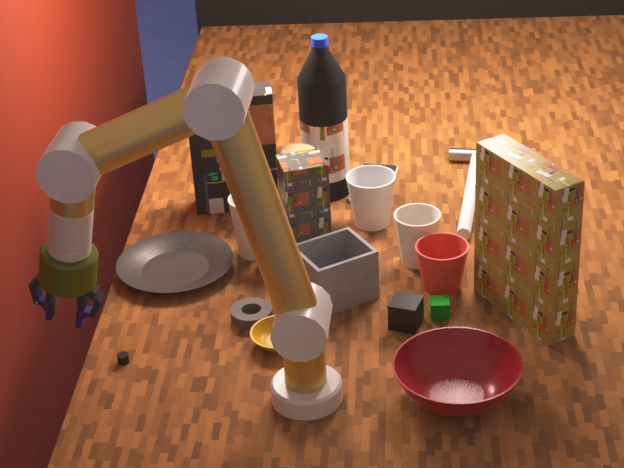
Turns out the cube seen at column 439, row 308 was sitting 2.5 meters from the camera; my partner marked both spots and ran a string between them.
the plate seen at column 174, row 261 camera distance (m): 2.7
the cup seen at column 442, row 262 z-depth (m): 2.5
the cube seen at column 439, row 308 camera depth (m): 2.5
